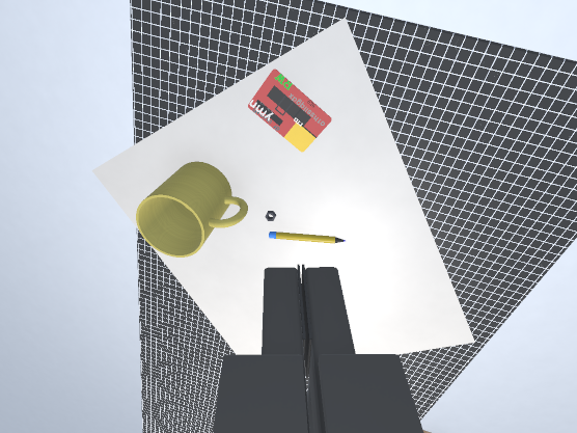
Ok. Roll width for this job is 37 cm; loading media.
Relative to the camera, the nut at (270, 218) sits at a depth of 48 cm.
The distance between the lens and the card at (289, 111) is 41 cm.
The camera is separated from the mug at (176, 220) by 47 cm.
